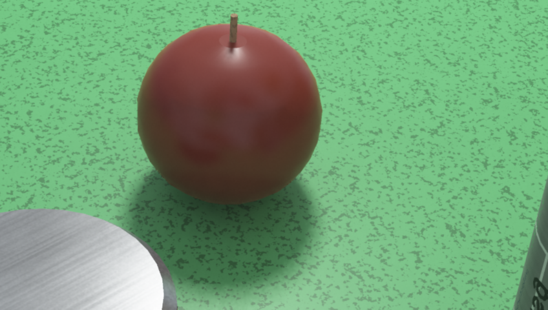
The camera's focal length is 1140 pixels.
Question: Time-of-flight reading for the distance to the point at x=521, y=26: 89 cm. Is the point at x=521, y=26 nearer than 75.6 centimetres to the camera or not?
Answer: No

